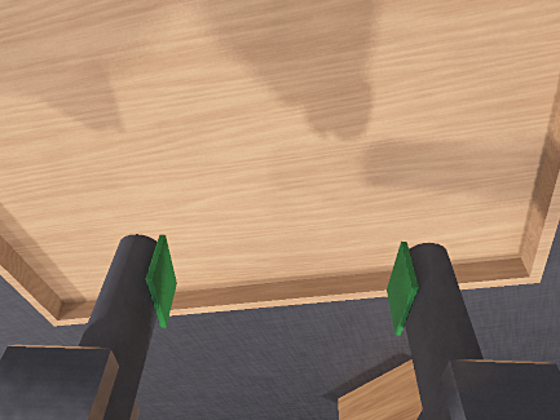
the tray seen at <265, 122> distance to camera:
167 mm
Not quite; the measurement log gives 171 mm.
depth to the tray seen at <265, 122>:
171 mm
